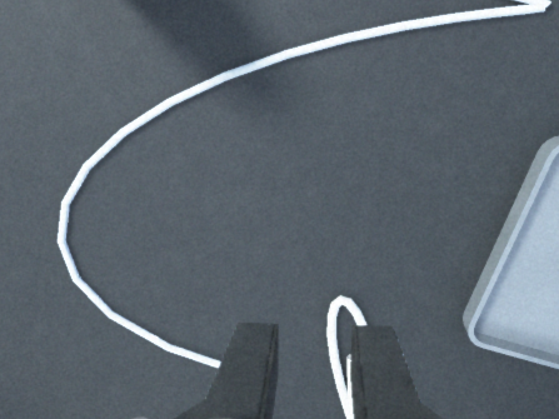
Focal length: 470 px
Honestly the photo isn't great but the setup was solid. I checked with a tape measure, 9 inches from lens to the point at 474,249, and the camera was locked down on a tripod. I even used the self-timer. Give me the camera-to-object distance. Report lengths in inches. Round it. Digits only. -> 9
